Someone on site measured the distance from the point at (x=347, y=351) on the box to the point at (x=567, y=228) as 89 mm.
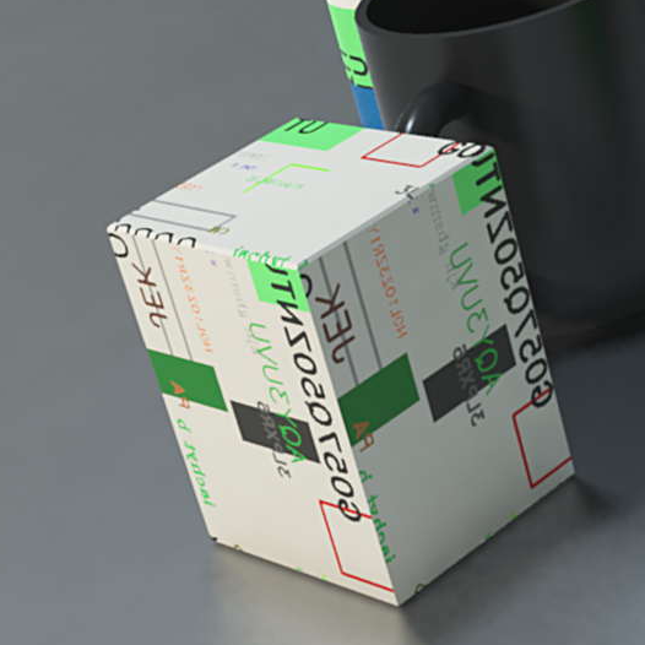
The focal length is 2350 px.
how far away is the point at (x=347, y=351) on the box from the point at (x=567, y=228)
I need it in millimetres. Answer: 89 mm
